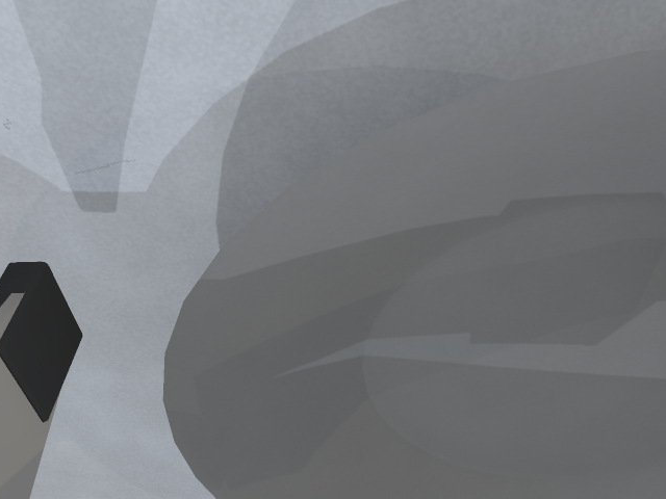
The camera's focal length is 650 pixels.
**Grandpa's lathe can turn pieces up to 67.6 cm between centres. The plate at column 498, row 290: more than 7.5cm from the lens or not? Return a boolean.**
True

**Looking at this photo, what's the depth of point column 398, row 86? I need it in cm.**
9.5cm.

